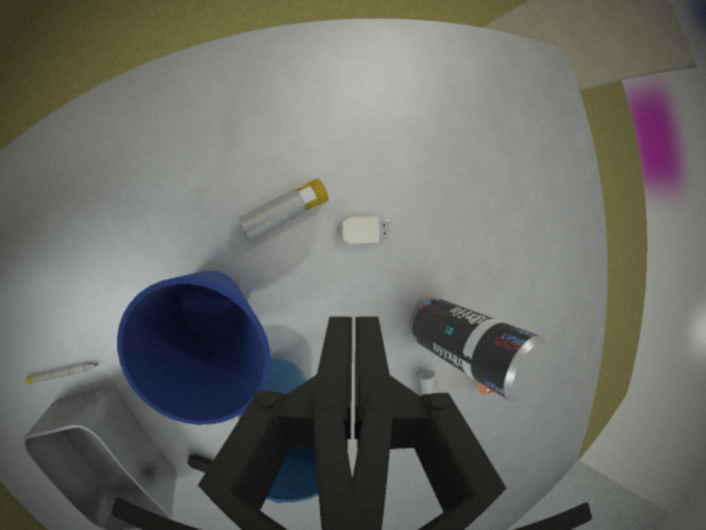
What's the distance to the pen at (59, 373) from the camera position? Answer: 6.5 inches
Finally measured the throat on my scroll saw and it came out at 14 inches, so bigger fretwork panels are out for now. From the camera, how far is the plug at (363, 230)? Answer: 9.8 inches
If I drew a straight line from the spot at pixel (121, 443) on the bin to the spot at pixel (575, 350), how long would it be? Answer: 27.3 inches
